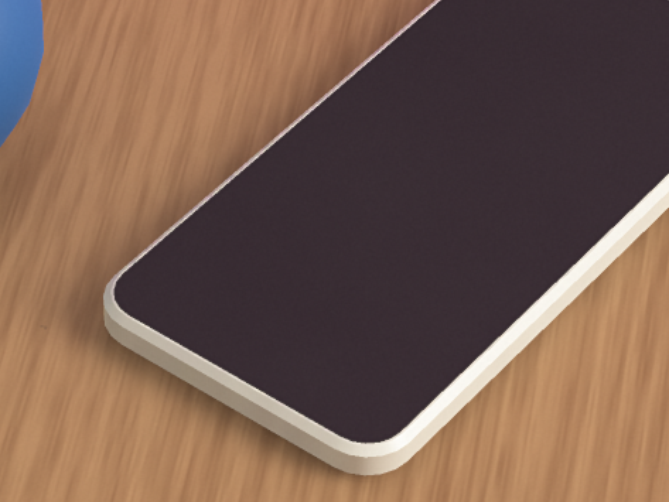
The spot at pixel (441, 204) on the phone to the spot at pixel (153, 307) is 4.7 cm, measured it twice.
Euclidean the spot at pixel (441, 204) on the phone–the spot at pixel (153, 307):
4.7 cm.
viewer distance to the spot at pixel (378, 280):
54.6 cm.
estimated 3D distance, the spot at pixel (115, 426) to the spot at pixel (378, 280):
4.4 cm.
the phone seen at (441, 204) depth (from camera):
55.8 cm.
